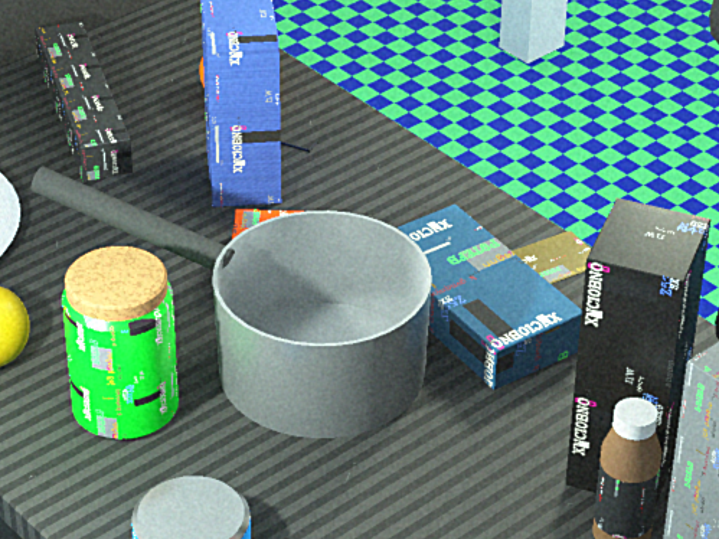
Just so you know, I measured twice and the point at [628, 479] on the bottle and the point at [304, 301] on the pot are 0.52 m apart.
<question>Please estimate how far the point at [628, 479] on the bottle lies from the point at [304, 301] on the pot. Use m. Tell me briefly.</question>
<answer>0.52 m</answer>
